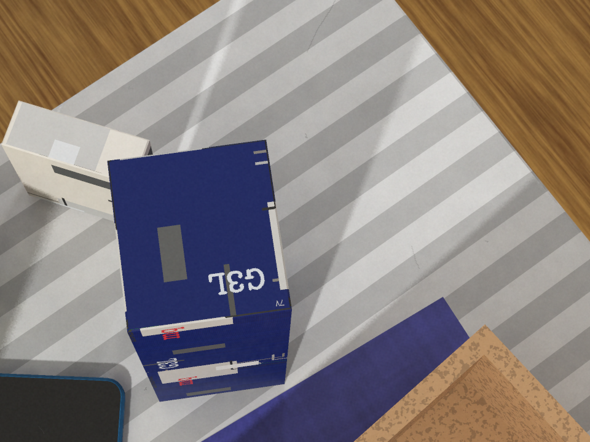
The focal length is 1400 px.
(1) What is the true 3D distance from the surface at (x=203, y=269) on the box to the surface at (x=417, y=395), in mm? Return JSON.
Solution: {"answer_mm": 160}
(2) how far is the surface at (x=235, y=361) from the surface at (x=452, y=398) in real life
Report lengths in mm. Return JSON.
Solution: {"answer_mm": 146}
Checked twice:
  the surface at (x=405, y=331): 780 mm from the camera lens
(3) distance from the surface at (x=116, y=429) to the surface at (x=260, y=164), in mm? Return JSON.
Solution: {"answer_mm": 219}
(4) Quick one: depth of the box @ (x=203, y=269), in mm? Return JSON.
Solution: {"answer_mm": 589}
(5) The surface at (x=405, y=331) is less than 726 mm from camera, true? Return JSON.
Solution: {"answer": false}
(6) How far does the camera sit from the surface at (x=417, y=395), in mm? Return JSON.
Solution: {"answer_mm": 695}
